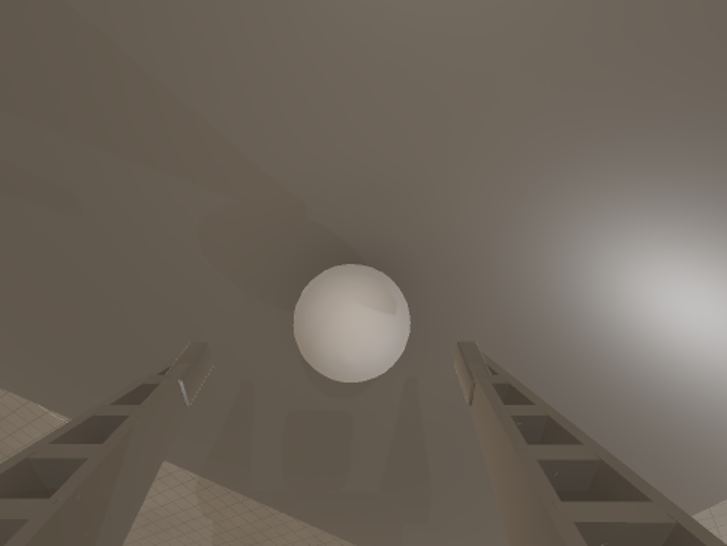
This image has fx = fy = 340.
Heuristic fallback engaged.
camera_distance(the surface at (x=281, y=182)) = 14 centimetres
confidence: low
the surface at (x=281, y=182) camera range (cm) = 12.6
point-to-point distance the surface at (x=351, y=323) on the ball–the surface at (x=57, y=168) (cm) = 12.9
